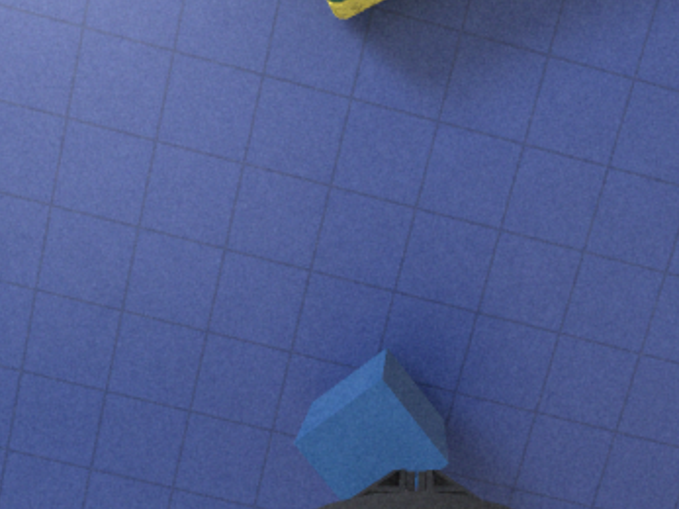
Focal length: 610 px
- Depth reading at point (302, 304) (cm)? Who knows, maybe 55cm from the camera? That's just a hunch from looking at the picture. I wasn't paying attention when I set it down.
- About 21cm
